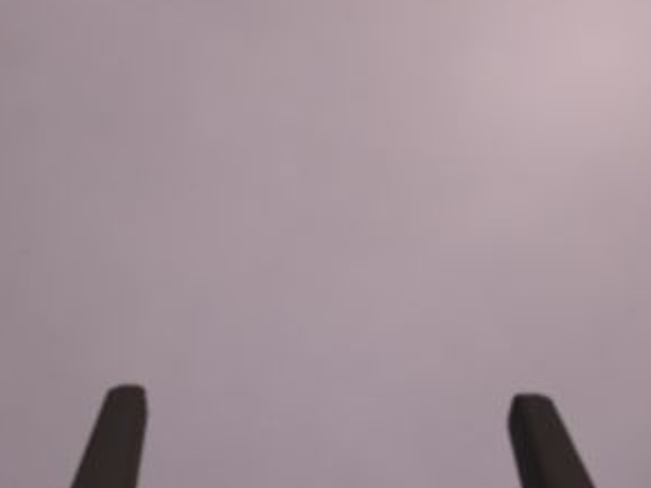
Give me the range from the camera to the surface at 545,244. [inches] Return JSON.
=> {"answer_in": 10.8}
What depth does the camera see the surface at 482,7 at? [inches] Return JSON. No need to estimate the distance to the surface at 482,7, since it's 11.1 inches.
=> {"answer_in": 11.1}
